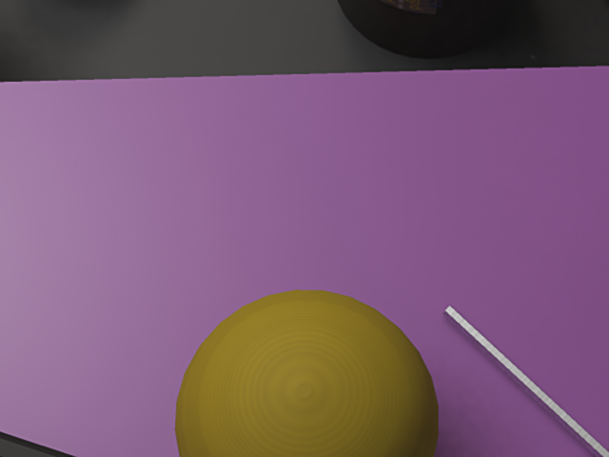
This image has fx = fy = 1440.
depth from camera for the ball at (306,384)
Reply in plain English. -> About 284 mm.
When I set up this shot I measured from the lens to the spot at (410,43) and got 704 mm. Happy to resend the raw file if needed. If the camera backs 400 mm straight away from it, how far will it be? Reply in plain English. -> It works out to 1104 mm.
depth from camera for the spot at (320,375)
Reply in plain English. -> 312 mm from the camera.
